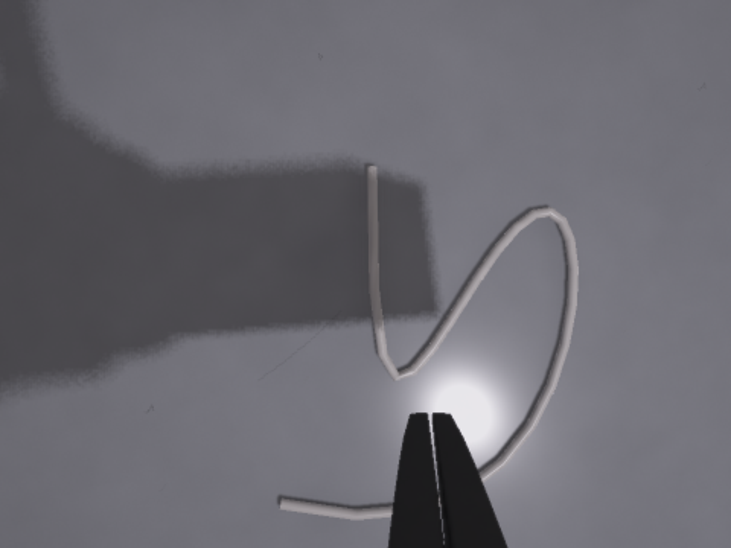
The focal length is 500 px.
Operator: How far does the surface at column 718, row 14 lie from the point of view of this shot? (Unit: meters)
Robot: ~0.223 meters
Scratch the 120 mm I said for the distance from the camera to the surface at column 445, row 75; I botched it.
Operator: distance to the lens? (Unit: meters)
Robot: ~0.215 meters
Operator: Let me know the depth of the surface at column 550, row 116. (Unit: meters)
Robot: ~0.219 meters
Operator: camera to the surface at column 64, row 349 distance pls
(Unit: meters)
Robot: ~0.209 meters
